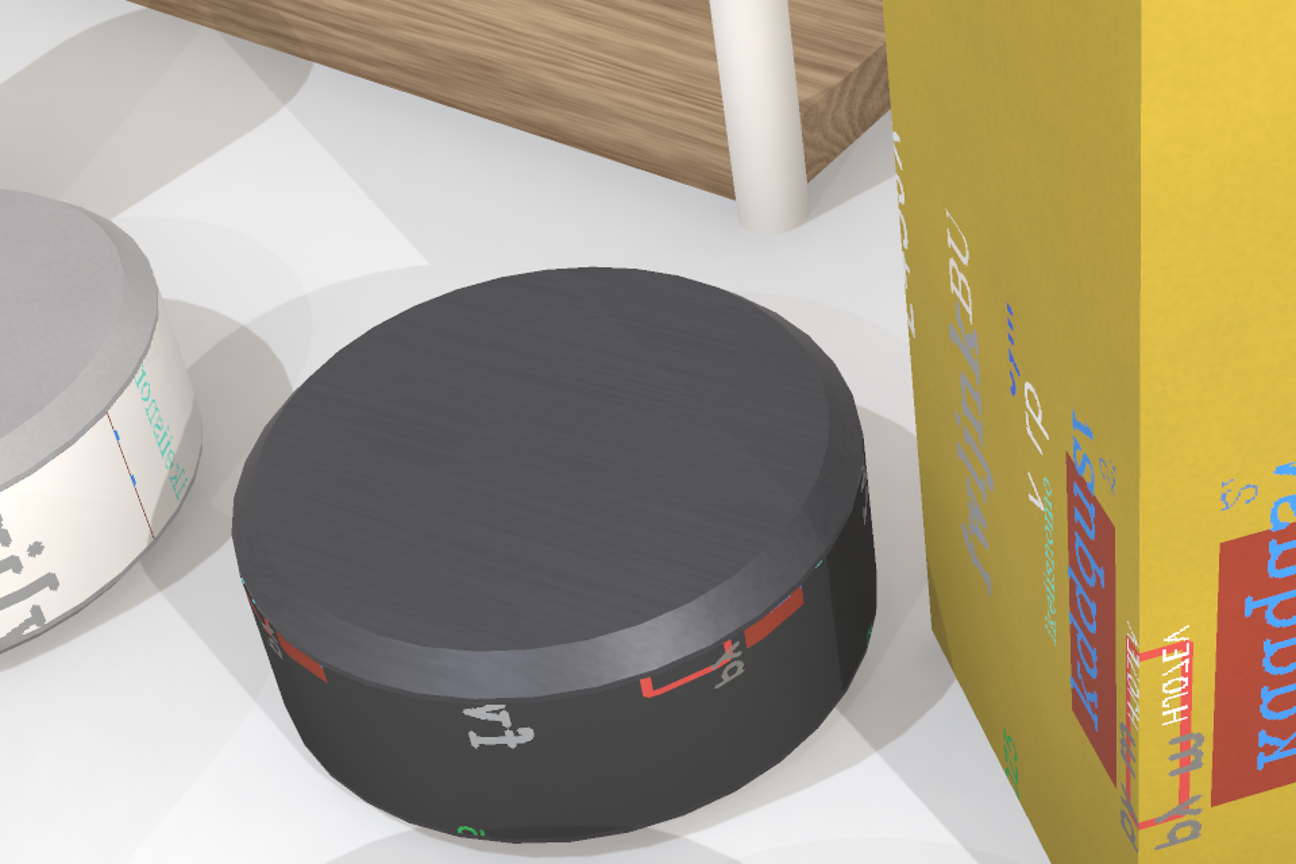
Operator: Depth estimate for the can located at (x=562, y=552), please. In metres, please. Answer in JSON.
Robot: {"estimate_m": 0.289}
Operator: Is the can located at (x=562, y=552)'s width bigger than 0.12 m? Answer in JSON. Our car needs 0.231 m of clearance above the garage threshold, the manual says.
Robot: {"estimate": false}
